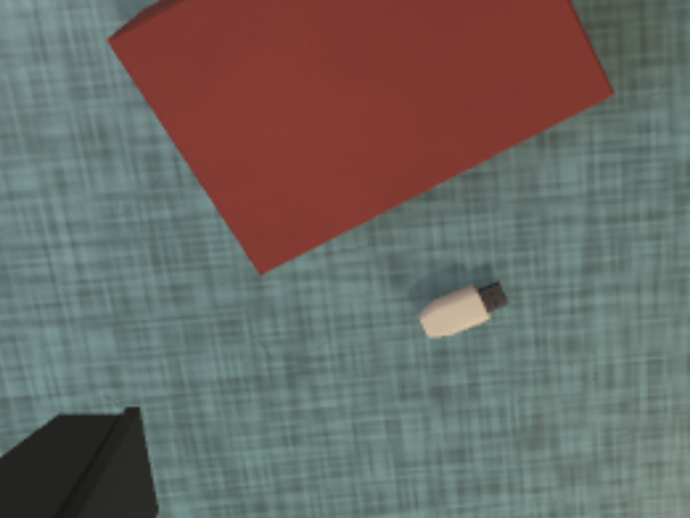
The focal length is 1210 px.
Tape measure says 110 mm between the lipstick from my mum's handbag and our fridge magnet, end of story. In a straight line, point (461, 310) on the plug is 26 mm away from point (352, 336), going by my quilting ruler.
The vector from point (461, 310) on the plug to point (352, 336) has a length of 26 mm.
